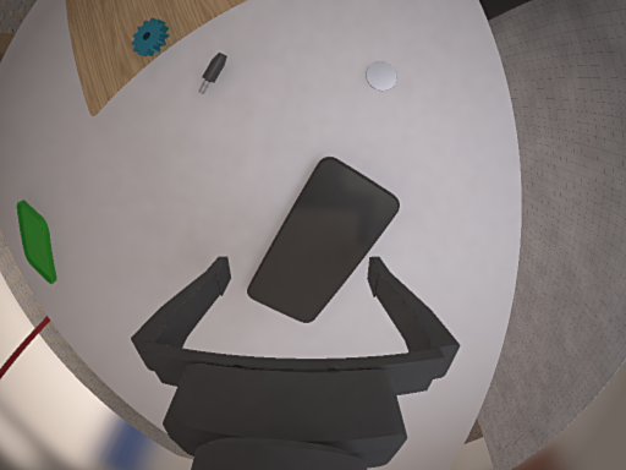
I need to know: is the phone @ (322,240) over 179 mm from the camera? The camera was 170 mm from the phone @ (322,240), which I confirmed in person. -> no
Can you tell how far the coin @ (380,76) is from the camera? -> roughly 128 mm
